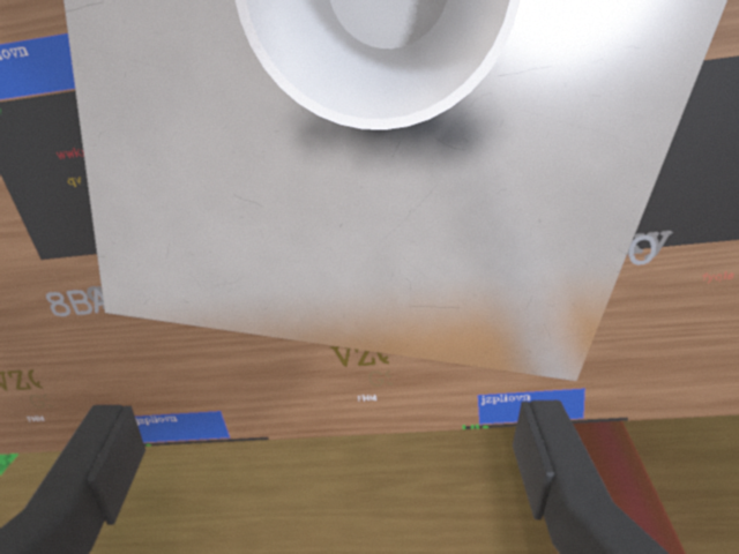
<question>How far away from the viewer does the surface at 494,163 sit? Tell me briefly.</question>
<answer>It's about 25.2 cm away.</answer>
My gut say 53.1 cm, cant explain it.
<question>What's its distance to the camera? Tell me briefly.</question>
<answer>The surface at 494,163 sits about 25.2 cm away.</answer>
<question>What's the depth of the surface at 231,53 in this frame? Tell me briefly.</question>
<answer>23.7 cm from the camera.</answer>
